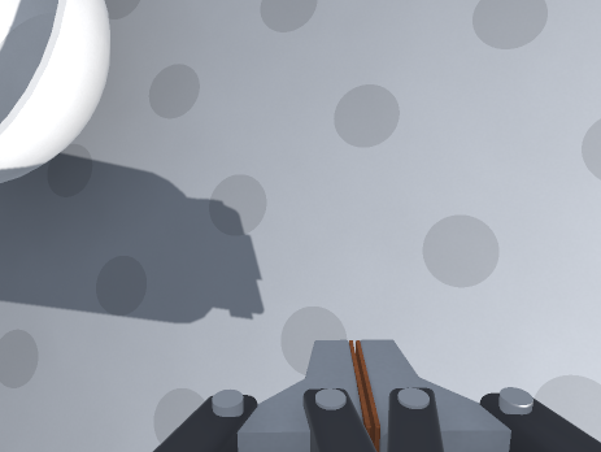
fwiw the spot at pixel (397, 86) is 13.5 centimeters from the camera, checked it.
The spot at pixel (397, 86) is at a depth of 13.5 centimeters.
